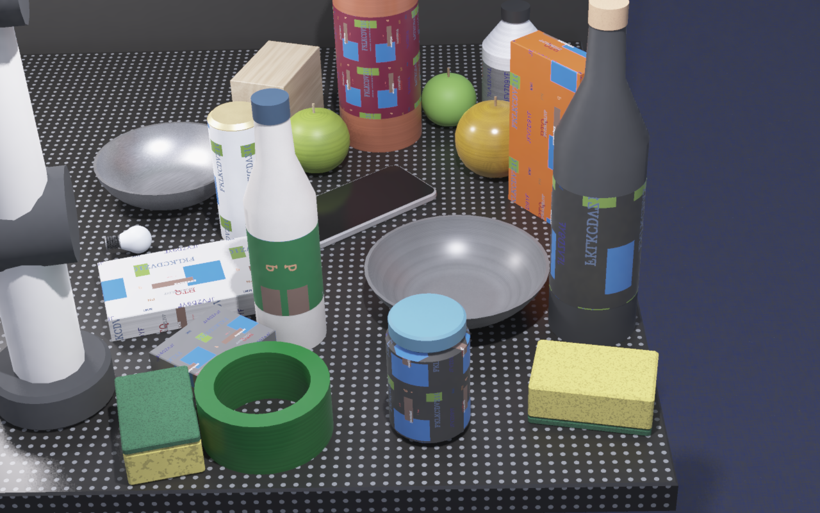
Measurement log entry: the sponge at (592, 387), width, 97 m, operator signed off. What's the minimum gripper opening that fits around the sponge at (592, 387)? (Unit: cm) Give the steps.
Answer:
97 m can't be right, so I'll go by the picture.
Distance ≈ 108.2 cm
Edge pixels: (529, 381), (654, 393)
Span in the image = √((654 - 529)² + (393 - 381)²) = 126 px
Focal length ≈ 1390 px
Real span = distance × span in the image / focal length = 108.2 × 126 / 1390 = 9.8 cm
